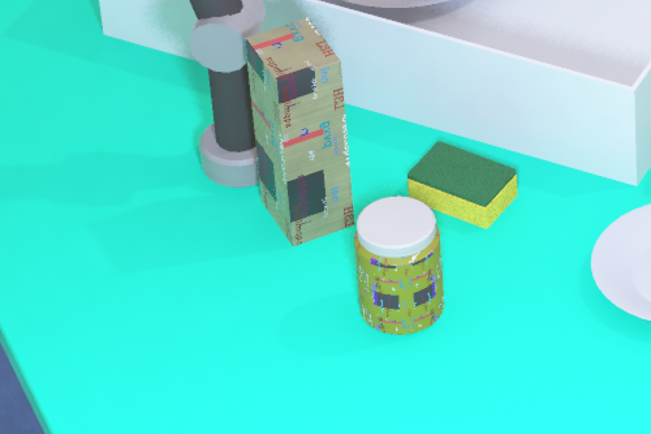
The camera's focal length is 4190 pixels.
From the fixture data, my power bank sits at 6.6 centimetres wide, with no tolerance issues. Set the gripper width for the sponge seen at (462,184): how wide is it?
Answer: 7 centimetres
